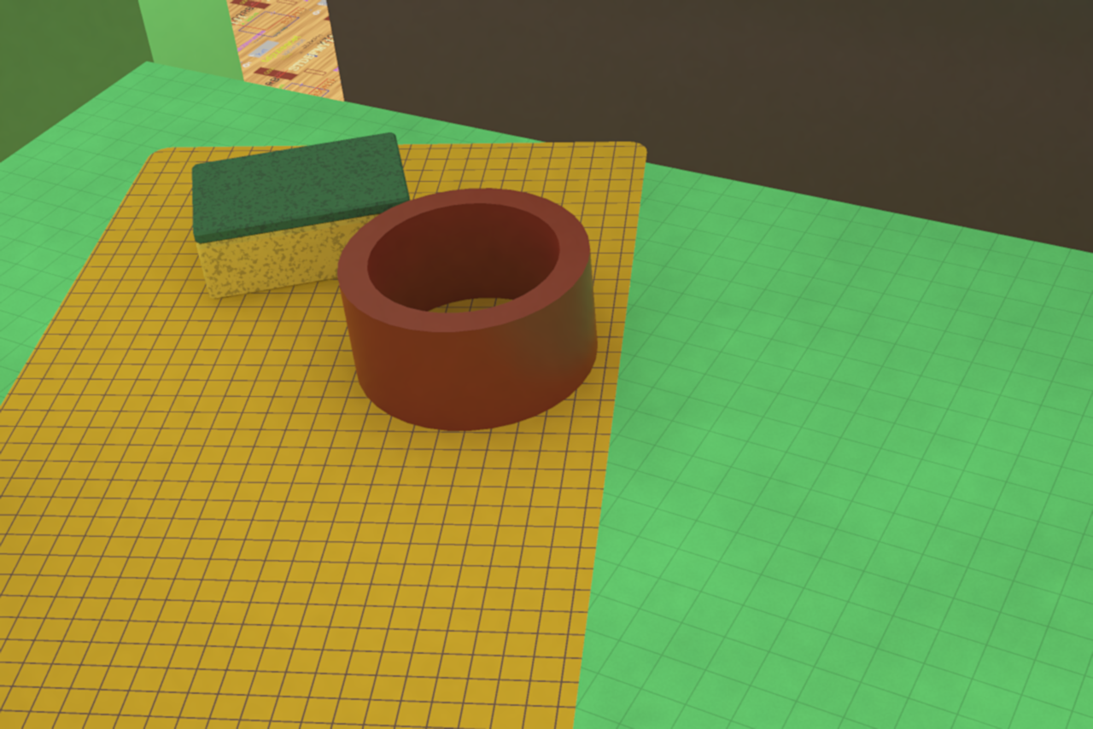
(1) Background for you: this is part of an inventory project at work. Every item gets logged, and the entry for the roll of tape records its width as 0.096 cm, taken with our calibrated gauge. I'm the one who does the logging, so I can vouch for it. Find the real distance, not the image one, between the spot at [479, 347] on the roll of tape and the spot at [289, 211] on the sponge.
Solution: about 0.14 meters
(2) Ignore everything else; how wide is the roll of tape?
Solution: I think there's been a mix-up: it looks like 0.096 meters, not 0.096 cm.
